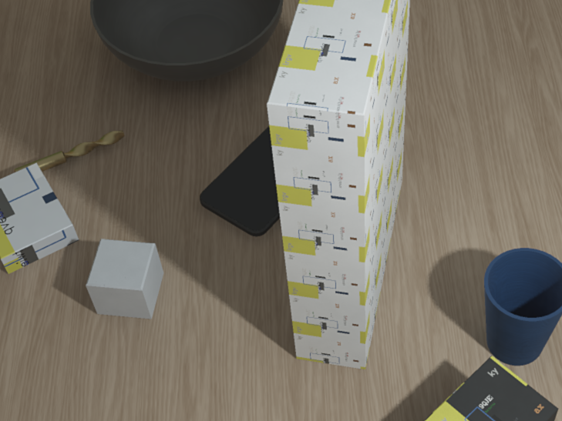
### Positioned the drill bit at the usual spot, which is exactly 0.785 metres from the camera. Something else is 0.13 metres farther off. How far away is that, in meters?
0.915 metres

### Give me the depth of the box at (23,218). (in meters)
0.732 metres

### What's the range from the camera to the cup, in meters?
0.671 metres

